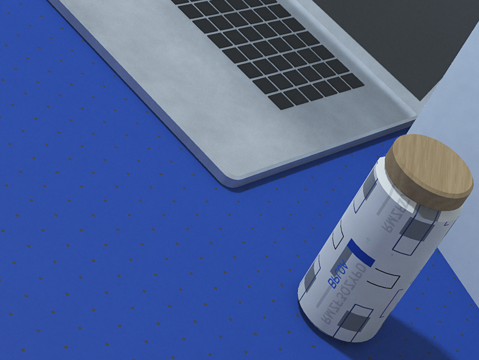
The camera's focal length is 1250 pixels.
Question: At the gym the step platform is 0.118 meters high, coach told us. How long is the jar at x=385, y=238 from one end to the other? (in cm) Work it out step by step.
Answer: Depth ≈ 80.2 cm
Opposite edges: (318, 329), (448, 146)
Size in the image = √((448 - 318)² + (329 - 146)²) = 224 px
True size = depth × size in the image / focal length = 80.2 × 224 / 1250 = 14.4 cm
